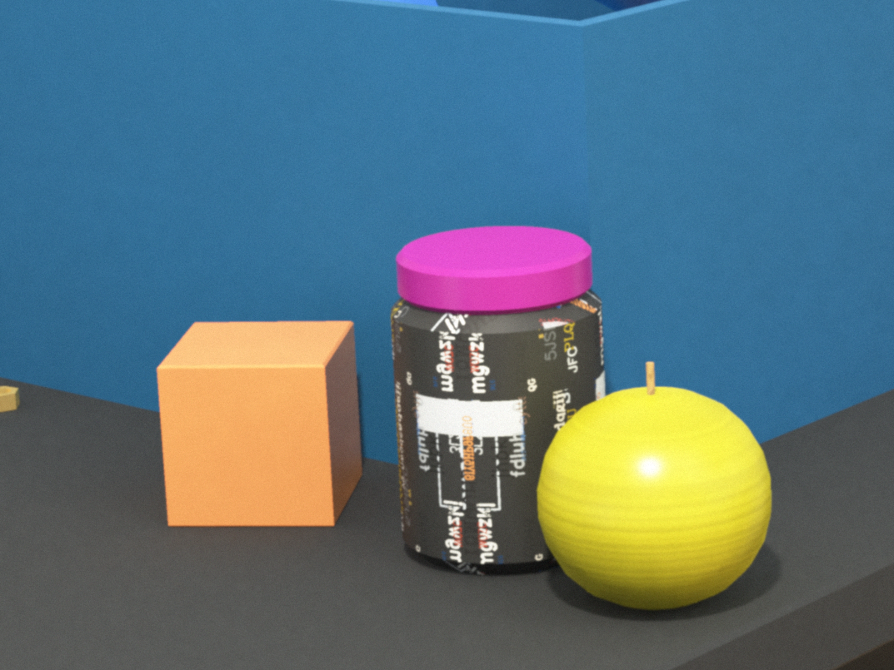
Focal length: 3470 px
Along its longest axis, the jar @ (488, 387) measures 4.6 in.
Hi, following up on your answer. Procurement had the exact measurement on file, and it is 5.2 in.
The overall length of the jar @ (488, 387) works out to 5.2 in.
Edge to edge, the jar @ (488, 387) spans 3 in.
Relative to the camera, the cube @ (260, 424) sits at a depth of 52.5 in.
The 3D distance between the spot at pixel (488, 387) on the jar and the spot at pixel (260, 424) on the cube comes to 4.7 in.
